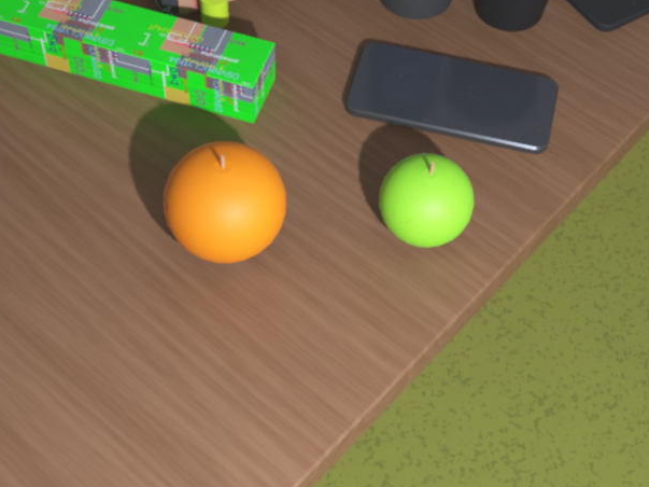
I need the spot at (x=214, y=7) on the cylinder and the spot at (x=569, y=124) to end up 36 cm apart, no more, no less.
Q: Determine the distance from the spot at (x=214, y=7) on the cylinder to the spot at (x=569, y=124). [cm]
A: 27.7 cm
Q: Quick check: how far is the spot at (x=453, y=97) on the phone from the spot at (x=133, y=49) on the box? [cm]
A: 23.3 cm
